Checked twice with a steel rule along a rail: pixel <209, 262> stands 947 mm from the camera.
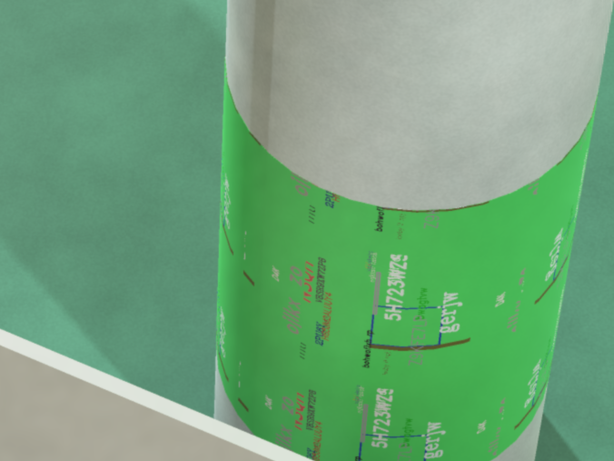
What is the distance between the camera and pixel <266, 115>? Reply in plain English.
758 mm from the camera.
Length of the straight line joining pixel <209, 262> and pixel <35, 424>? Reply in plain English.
112 mm
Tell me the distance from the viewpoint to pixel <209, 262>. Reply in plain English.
The depth is 947 mm.
